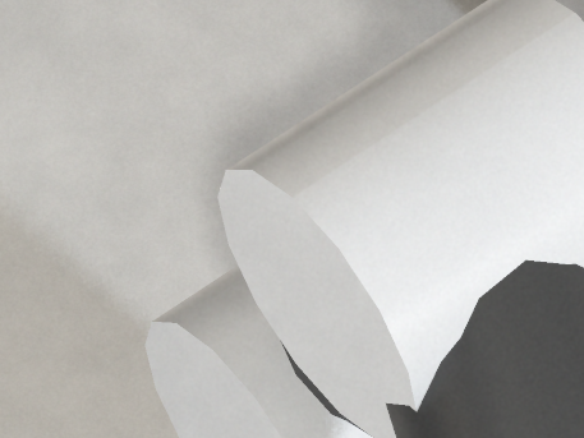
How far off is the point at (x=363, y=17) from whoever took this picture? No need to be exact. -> 222 centimeters
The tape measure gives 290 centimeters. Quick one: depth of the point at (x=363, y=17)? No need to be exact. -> 290 centimeters
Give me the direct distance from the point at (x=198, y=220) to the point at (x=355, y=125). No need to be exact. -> 51 centimeters
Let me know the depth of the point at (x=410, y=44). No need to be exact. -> 289 centimeters
